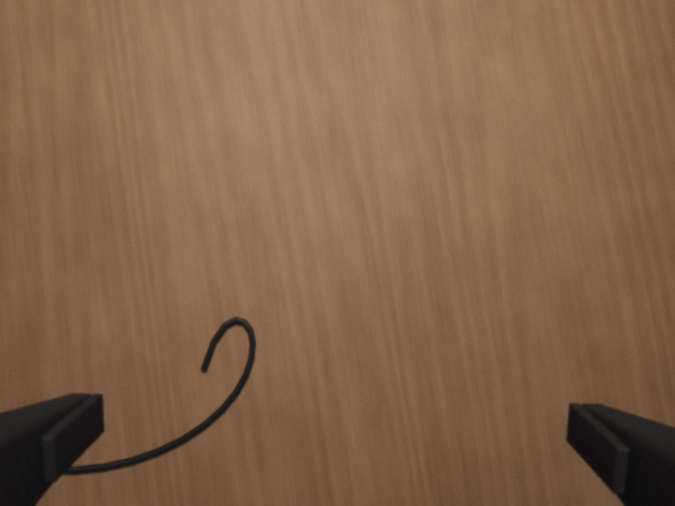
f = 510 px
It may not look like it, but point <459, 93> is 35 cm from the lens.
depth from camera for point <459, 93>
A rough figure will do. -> 35 cm.
